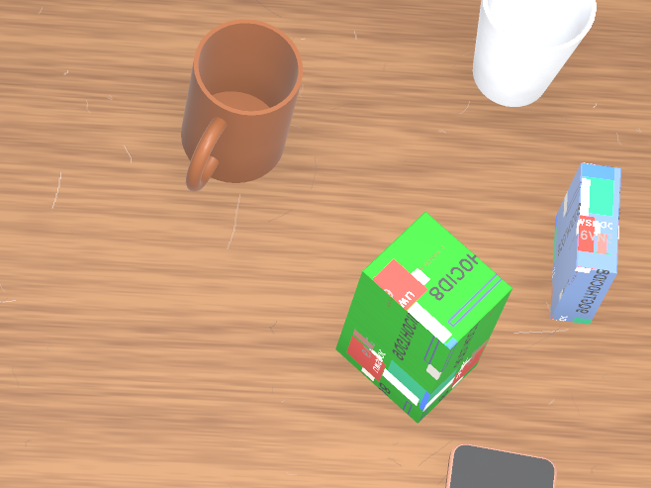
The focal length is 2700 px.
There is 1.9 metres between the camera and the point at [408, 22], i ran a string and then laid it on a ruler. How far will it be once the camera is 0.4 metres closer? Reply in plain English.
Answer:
Going by the figure you gave, it's 1.5 metres.
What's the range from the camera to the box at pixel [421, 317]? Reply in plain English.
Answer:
1.66 metres from the camera.
